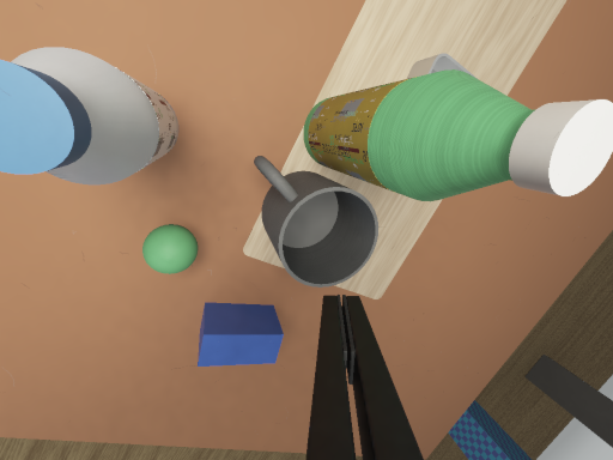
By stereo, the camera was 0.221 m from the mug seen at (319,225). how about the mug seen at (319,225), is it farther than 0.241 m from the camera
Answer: nope
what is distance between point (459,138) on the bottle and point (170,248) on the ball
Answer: 0.158 m
